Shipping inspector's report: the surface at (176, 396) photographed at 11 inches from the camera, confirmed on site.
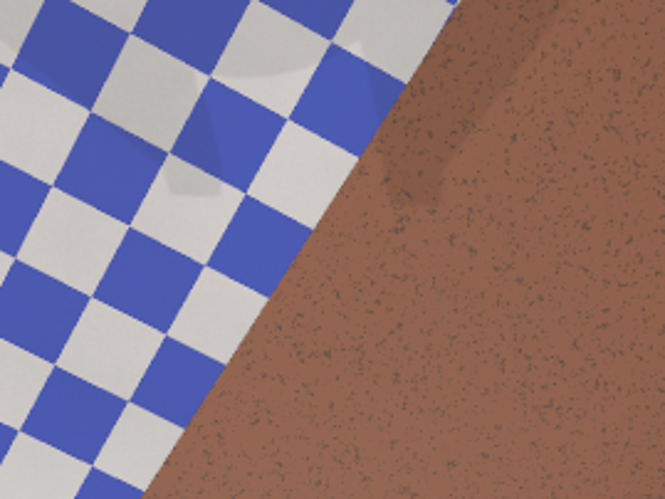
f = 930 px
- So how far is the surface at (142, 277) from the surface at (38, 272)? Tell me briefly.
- The surface at (142, 277) and the surface at (38, 272) are 1.2 inches apart.
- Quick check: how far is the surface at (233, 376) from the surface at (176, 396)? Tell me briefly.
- Taking depth into account, the surface at (233, 376) and the surface at (176, 396) are 0.7 inches apart.
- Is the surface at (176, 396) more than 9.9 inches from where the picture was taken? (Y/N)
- Y
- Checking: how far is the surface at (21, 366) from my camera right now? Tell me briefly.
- The surface at (21, 366) has a depth from the camera of 10.8 inches.
